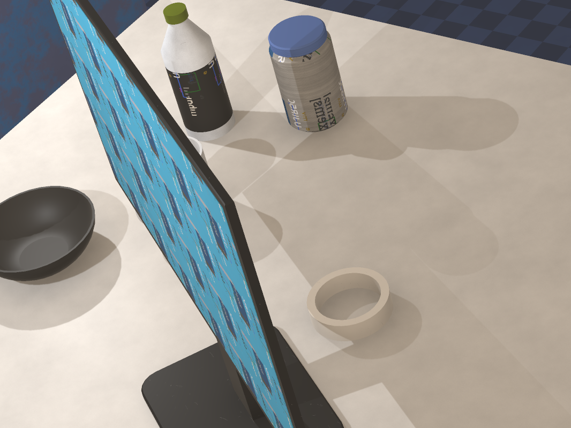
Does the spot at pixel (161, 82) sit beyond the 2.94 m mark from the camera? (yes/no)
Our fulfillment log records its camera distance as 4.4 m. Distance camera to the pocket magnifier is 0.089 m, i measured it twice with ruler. yes
